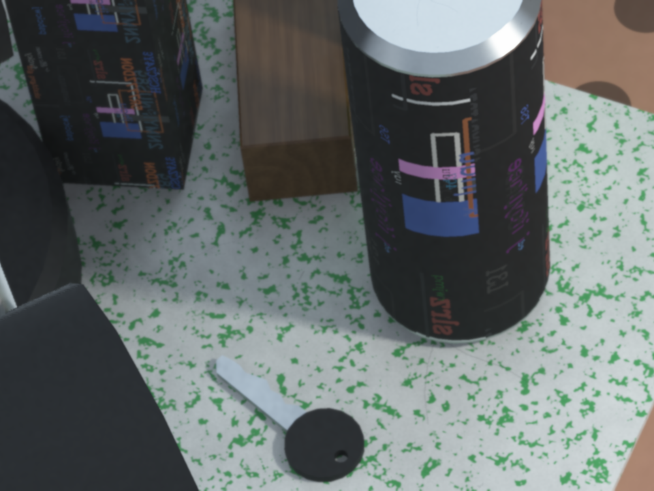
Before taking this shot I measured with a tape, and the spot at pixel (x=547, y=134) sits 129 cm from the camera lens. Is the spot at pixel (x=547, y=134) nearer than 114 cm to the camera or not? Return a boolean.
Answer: false
